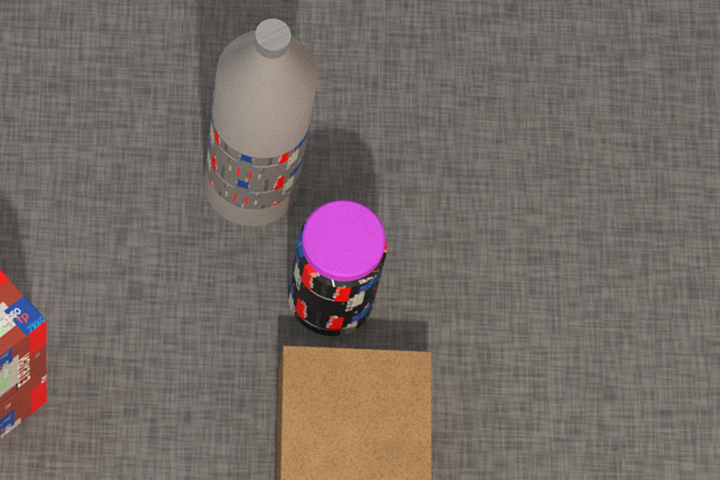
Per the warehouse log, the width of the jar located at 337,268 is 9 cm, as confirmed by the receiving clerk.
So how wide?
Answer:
The answer is 9 cm.
